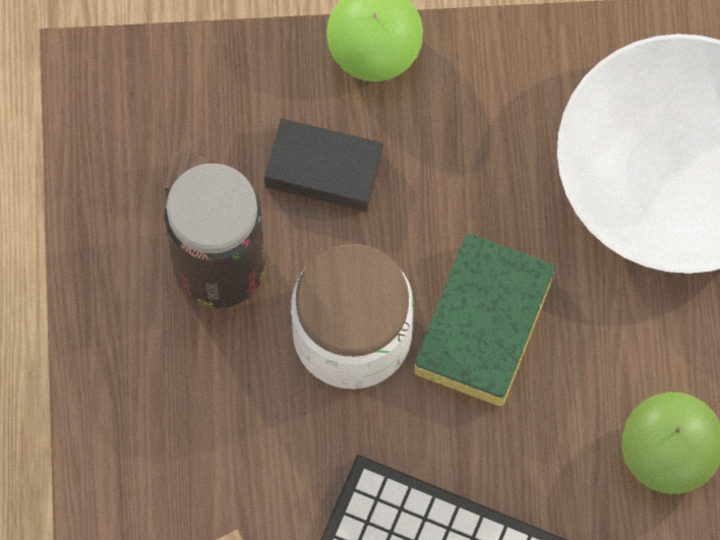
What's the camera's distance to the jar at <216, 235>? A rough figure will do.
about 2.4 m
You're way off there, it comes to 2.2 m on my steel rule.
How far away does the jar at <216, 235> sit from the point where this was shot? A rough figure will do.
2.2 m
